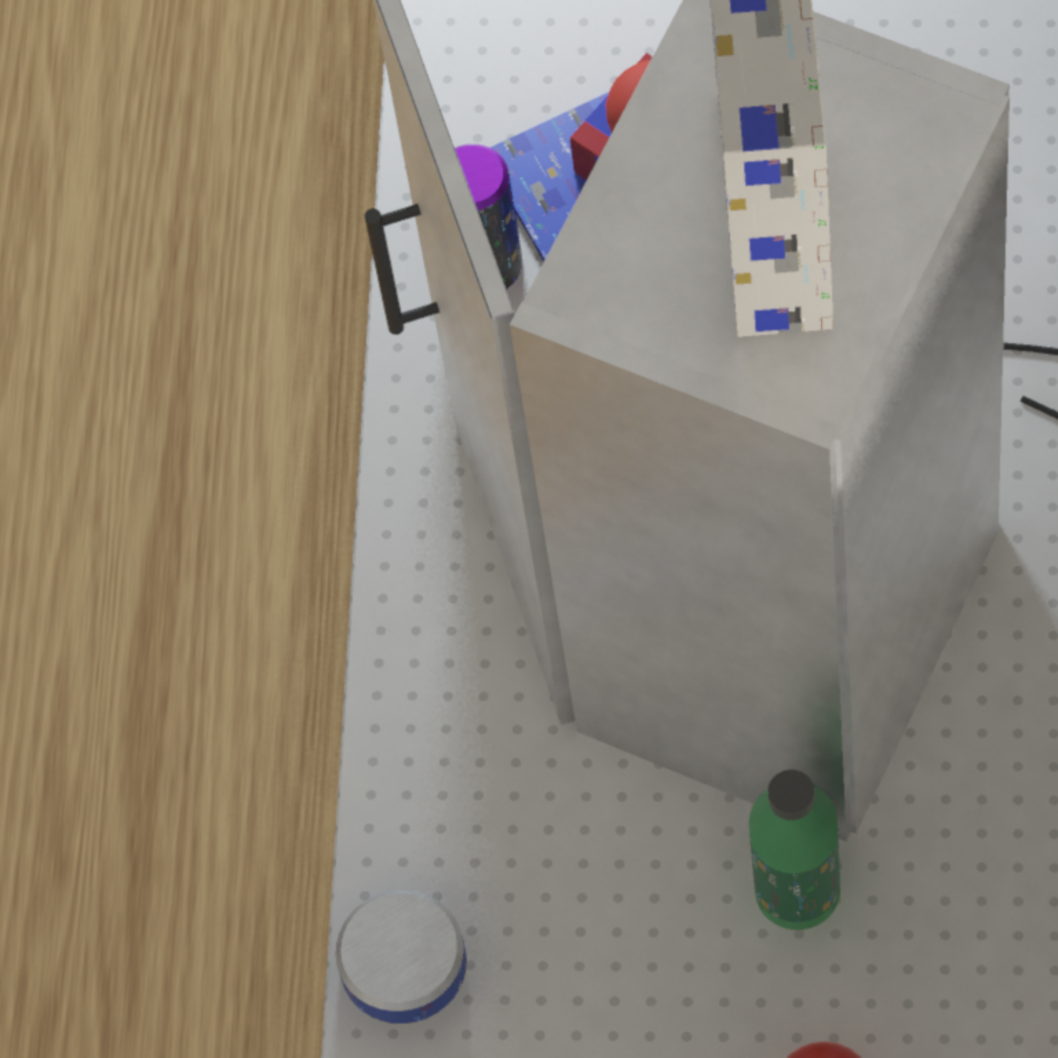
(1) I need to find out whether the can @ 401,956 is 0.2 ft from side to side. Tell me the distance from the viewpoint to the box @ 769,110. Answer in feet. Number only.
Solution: 8.9
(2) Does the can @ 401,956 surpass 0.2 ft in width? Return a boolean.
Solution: True
